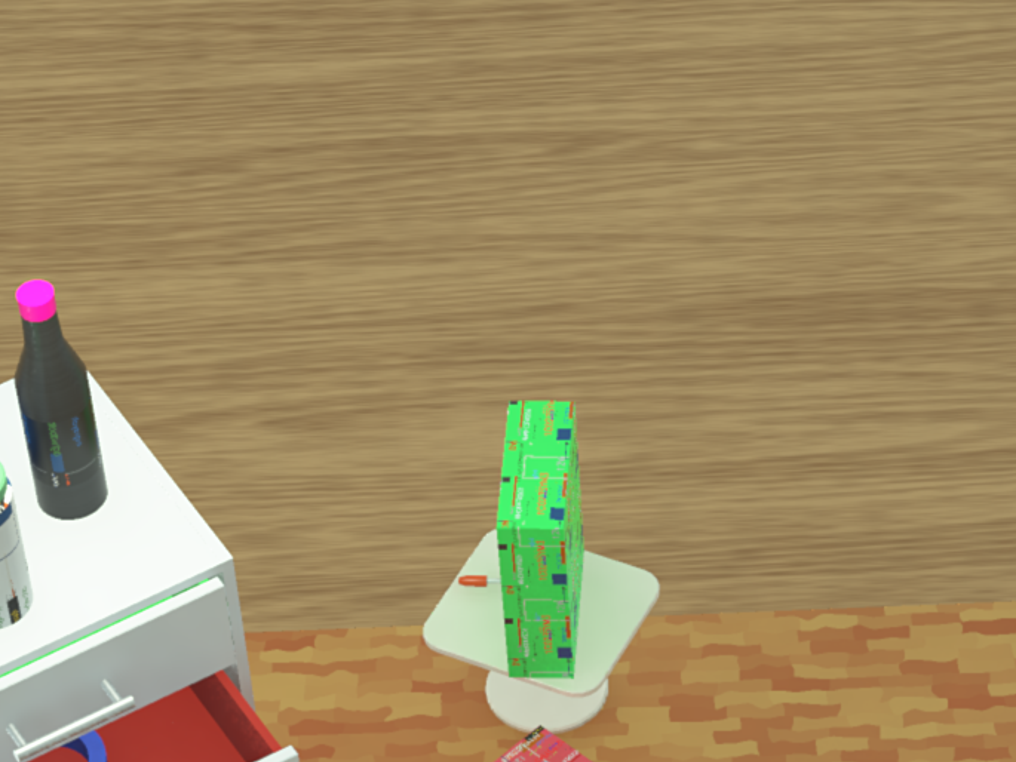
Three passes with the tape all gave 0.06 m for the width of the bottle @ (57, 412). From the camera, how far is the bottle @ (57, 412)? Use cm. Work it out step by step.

Physical size = 6.0 cm (as stated)
Edges: (20, 406), (90, 393)
Apparent size = sqrt((90 - 20)^2 + (406 - 393)^2) = 71 px
Focal length ≈ 4390 px
Distance from the camera = focal length * physical size / apparent size = 4390 * 6.0 / 71 = 371.0 cm
